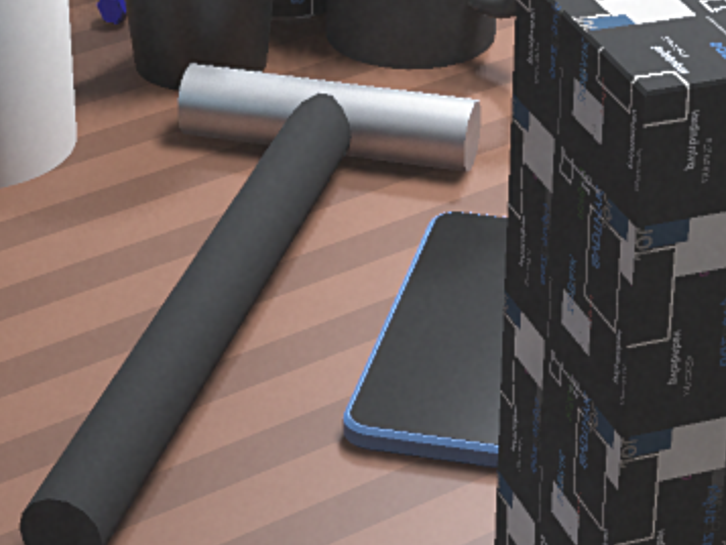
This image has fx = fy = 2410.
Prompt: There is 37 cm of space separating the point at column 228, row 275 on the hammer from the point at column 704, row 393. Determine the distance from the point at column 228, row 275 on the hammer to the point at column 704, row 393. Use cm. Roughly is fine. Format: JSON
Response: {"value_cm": 37}

